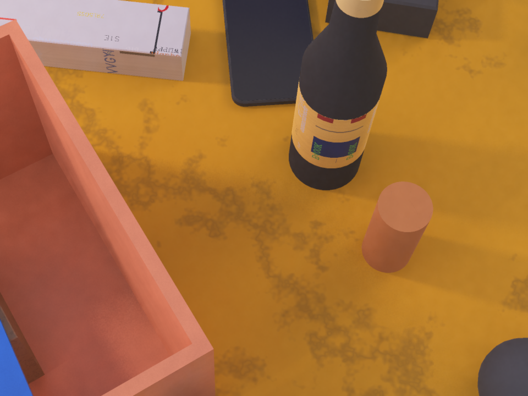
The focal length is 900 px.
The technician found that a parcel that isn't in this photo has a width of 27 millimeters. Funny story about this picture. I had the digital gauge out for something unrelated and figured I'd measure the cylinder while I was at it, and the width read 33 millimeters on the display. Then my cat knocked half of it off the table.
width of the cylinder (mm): 33
